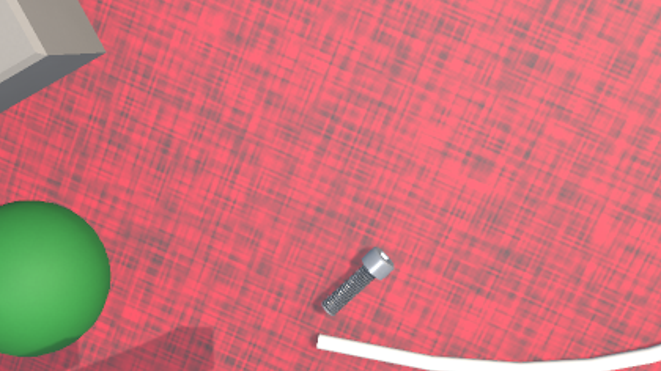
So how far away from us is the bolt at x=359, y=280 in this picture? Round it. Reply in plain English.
That's 21 cm.

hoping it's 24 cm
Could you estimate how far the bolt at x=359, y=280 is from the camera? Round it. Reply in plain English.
Looks like 21 cm.

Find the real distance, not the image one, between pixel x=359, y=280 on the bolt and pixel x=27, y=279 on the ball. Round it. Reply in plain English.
roughly 8 cm

